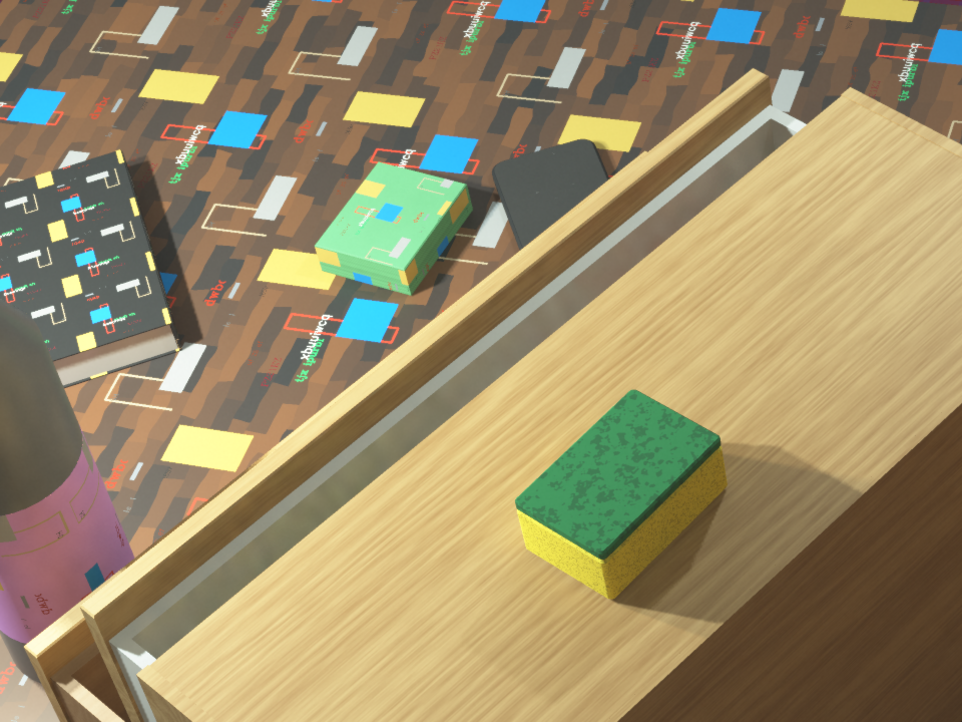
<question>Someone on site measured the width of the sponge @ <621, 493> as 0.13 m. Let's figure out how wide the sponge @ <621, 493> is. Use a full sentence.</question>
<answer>Measured across, the sponge @ <621, 493> comes to 0.13 m.</answer>
